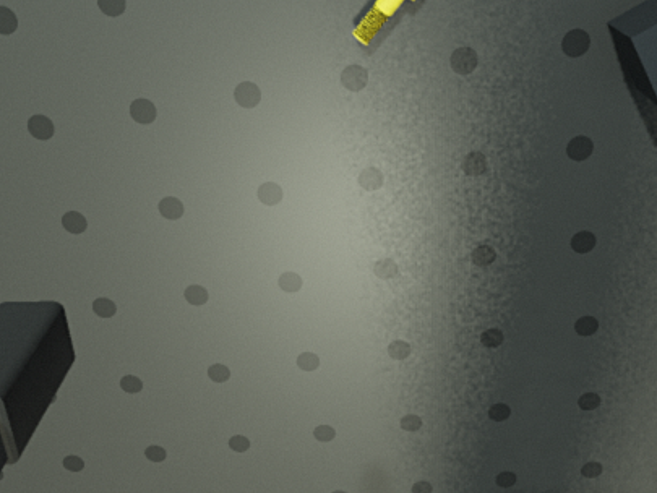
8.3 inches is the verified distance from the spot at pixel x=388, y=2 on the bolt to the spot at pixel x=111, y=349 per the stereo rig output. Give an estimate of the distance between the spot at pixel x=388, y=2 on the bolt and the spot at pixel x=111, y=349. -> I get 8.3 inches.
